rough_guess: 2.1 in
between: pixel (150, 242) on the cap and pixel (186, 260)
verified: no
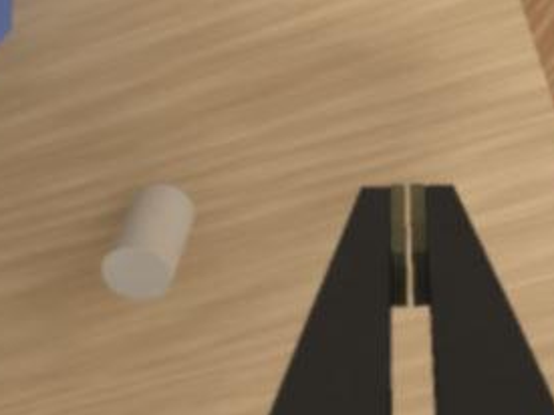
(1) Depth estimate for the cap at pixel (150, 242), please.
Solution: 9.5 in
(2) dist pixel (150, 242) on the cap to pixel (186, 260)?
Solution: 1.5 in
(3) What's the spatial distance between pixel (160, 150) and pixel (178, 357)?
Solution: 3.2 in
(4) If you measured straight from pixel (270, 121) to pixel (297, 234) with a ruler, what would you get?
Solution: 1.5 in
